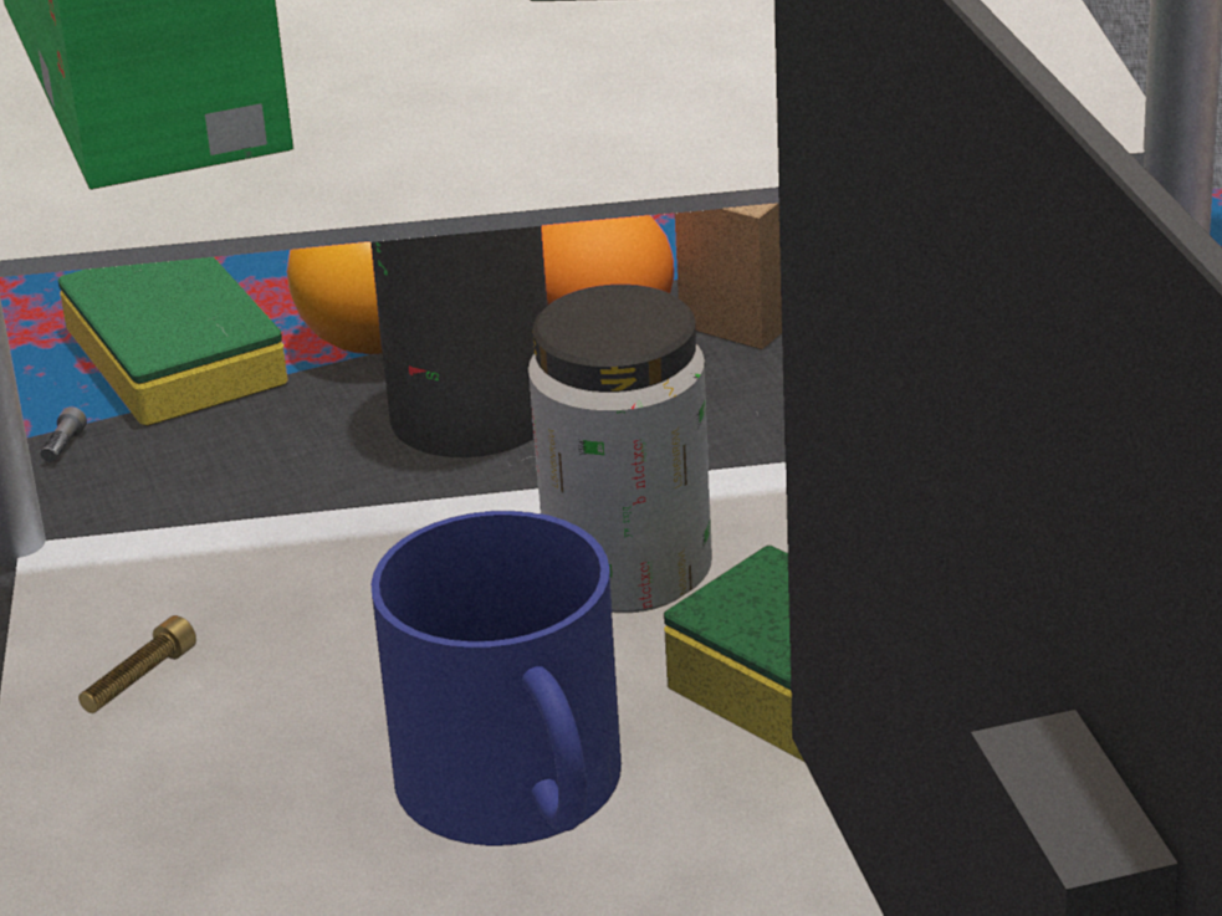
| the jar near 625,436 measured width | 3 in. |
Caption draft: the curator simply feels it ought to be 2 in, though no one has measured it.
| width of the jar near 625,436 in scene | 3 in. |
